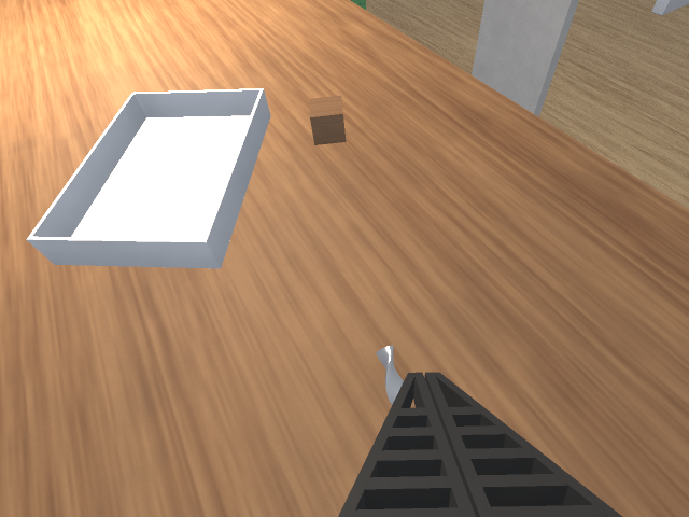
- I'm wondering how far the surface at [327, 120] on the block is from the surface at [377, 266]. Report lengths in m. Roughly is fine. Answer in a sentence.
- My estimate is 0.13 meters.
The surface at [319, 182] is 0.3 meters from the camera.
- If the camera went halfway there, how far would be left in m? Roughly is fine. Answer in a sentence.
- Going by the figure you gave, it's 0.15 meters.
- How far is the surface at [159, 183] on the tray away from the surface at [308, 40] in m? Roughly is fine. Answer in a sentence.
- I get 0.24 meters.
